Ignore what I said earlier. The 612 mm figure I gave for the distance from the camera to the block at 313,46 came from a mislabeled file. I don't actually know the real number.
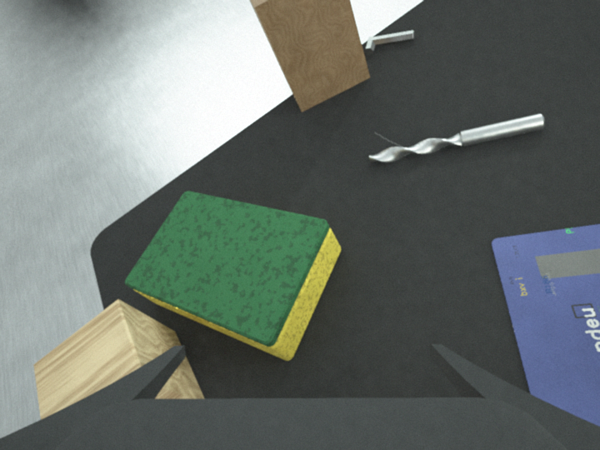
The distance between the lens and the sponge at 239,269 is 206 mm.
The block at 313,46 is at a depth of 269 mm.
